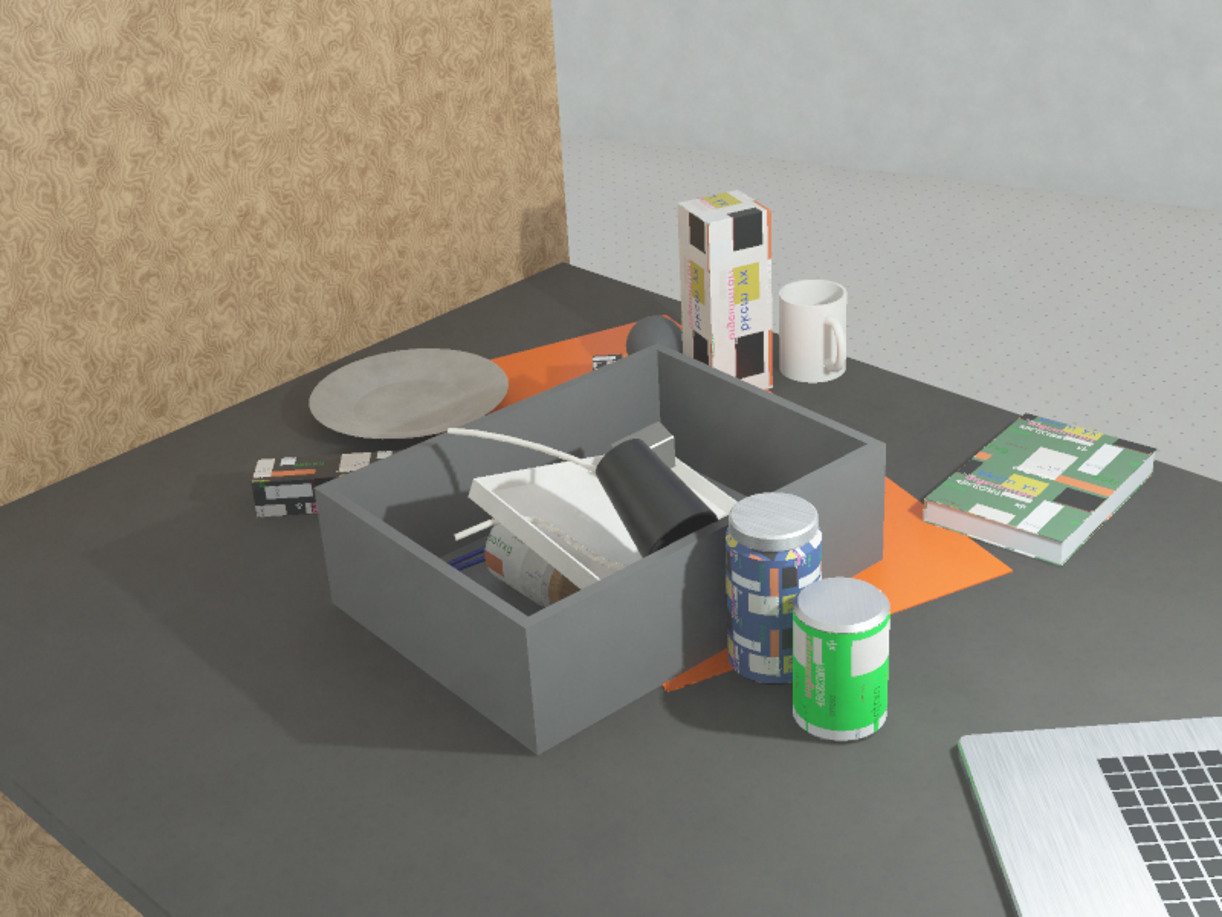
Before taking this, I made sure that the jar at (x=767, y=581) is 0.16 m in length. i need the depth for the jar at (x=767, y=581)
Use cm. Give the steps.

True size = 16.0 cm, as given
Opposite edges: (773, 492), (773, 683)
Size in the image = 683 − 492 = 191 px
Focal length ≈ 1710 px
Depth = focal length × true size / size in the image = 1710 × 16.0 / 191 = 143.2 cm
